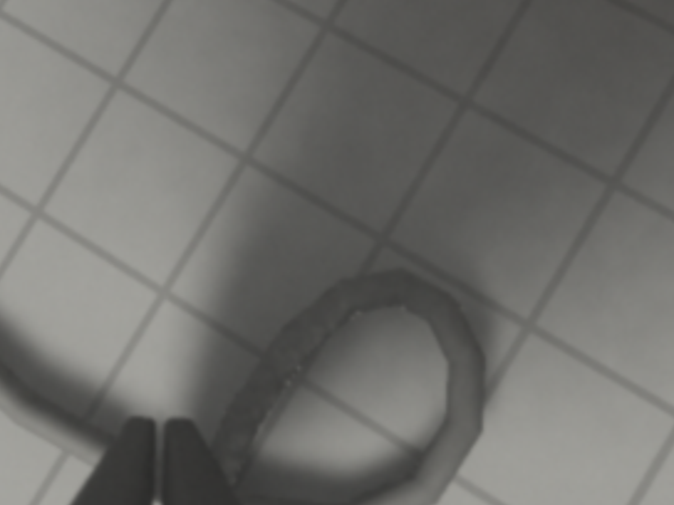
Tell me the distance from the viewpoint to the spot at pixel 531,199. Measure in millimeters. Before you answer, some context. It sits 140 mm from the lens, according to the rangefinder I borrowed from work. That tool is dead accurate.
140 mm

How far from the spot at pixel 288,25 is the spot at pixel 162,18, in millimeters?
Roughly 16 mm

